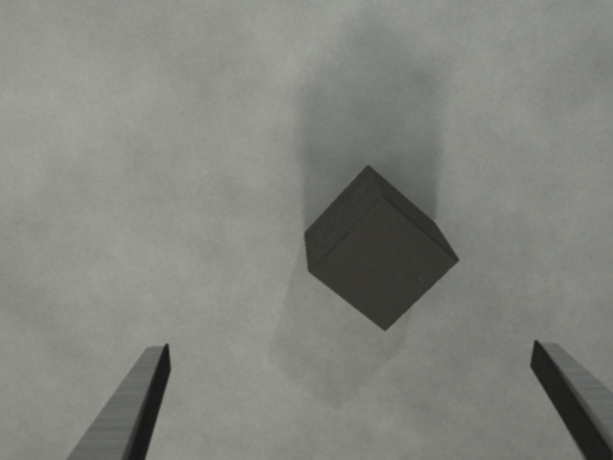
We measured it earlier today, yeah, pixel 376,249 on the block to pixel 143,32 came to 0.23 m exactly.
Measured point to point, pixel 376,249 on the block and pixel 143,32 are 0.23 m apart.
